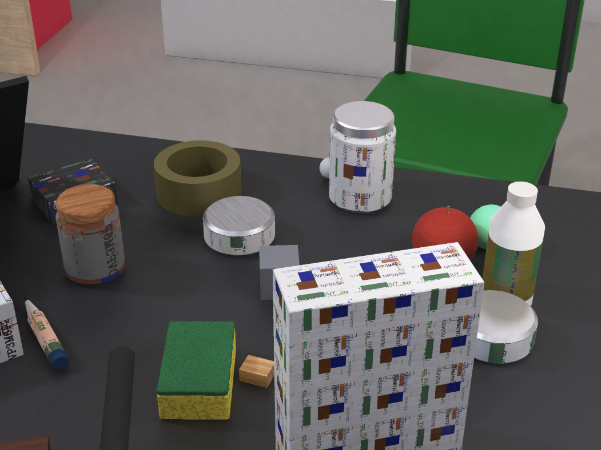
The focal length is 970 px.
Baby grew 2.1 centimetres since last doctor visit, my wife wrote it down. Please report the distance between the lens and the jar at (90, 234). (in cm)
roughly 104.3 centimetres
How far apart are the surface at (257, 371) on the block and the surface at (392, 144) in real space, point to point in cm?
roughly 36.3 centimetres
